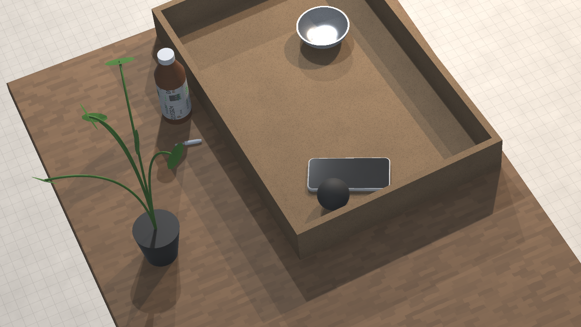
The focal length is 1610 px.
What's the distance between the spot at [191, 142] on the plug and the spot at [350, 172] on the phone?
0.3 metres
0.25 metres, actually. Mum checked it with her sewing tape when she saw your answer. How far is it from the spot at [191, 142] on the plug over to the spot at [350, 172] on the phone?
0.25 metres
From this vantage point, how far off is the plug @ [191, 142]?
2.44 metres
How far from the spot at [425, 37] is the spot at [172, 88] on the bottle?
1.04 metres
